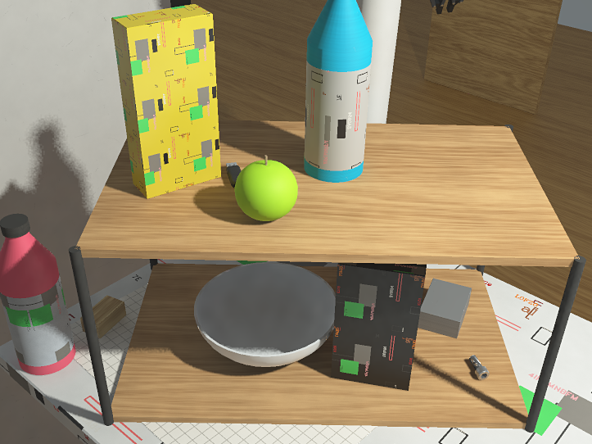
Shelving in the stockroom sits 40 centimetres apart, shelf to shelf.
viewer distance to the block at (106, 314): 93 centimetres
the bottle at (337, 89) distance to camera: 73 centimetres
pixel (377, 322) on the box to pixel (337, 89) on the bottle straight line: 26 centimetres
